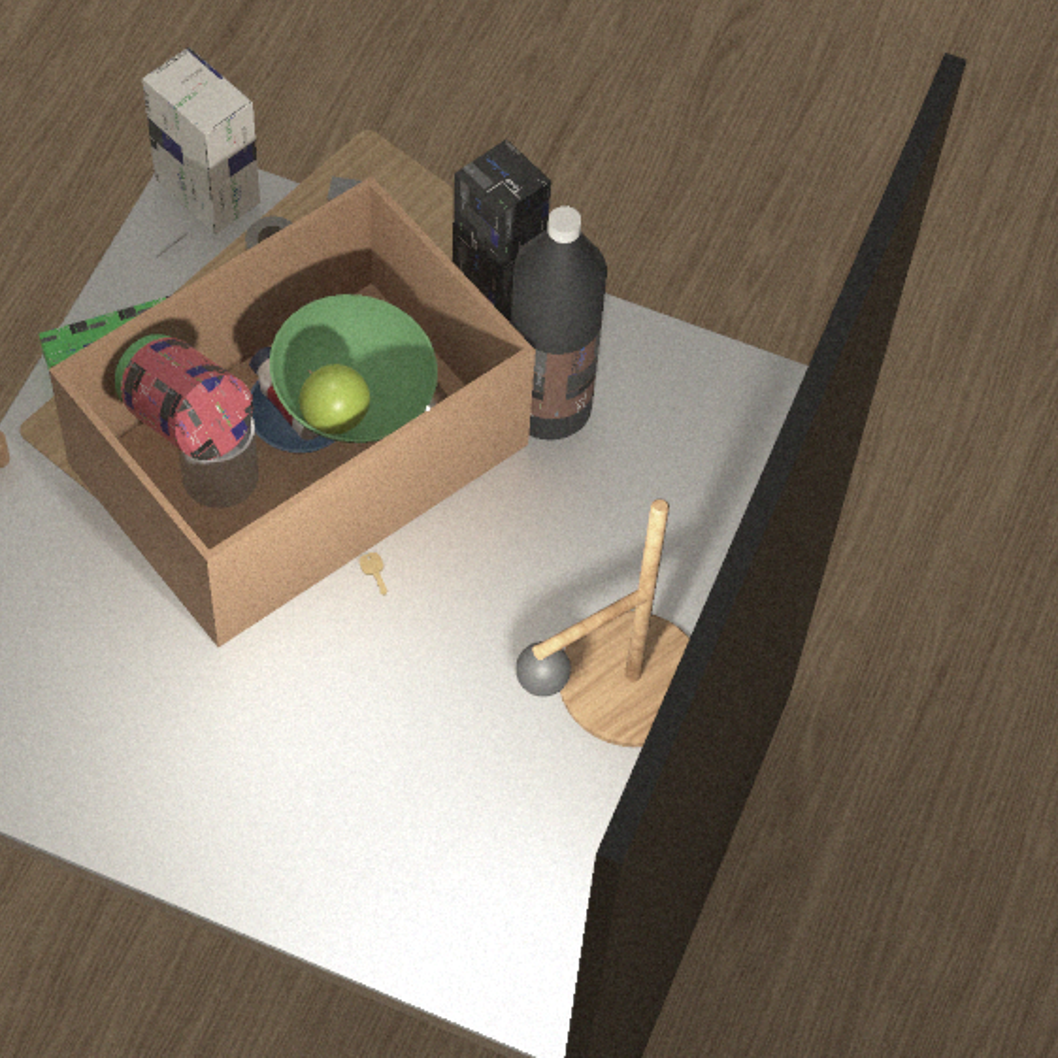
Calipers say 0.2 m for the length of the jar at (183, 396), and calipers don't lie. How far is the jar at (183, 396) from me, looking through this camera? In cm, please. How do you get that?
Actual size = 20.0 cm (your figure)
Endpoints: (122, 355), (243, 437)
Apparent size = sqrt((243 - 122)**2 + (437 - 355)**2) = 146 px
Focal length ~ 2650 px
Distance from the camera = focal length * actual size / apparent size = 2650 * 20.0 / 146 = 363.0 cm
